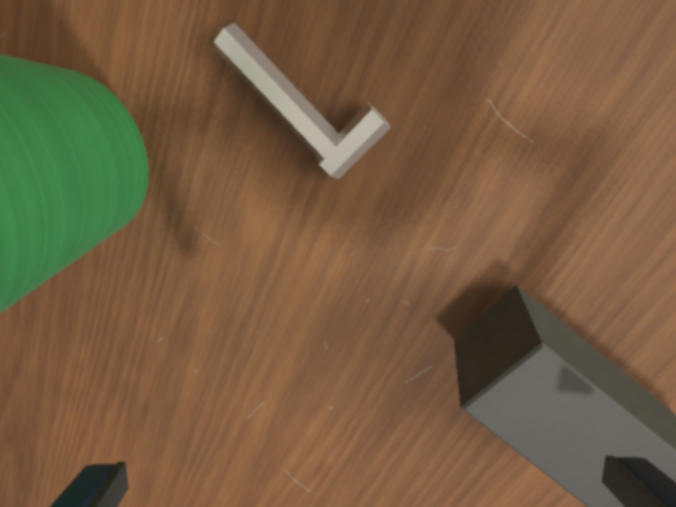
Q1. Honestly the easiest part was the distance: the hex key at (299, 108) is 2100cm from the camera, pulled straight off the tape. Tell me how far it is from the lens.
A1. 2100cm can't be right. It looks like about 13.2cm.

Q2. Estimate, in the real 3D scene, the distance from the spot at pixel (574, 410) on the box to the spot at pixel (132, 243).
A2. About 15.4cm.

